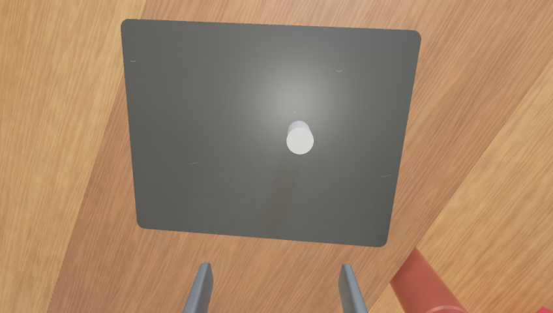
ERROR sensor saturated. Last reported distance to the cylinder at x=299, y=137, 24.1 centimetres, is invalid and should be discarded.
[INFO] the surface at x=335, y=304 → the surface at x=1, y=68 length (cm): 143.7
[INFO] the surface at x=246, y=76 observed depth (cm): 36.1
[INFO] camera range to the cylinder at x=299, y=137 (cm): 30
